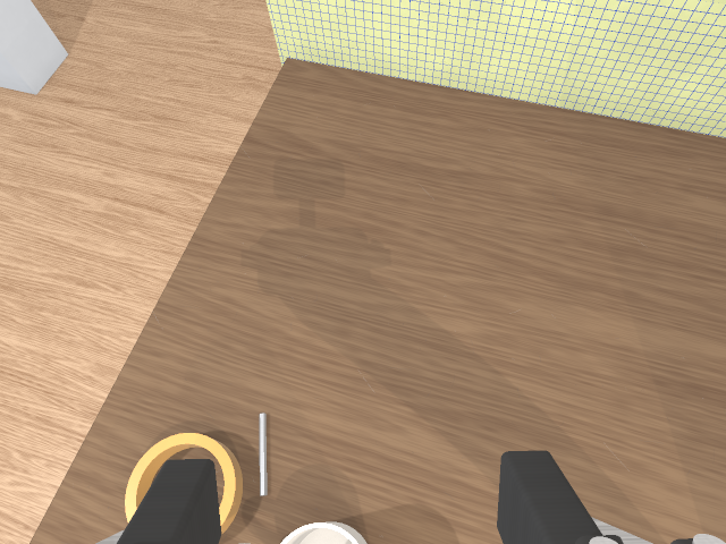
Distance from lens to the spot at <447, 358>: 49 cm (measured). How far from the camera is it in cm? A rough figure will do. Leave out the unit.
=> 49
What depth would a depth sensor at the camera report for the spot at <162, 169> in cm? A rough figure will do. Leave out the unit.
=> 158
